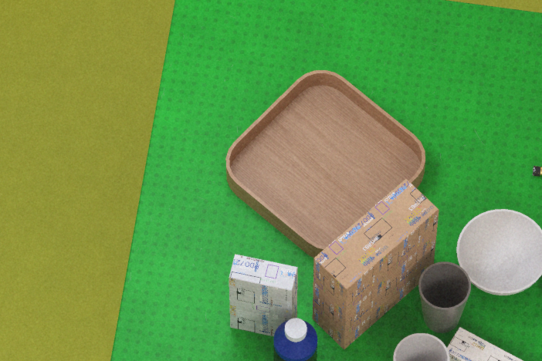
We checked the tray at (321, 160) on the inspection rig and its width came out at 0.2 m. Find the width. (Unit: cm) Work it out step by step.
Real span ≈ 20.0 cm (given)
Answer: 20.0 cm
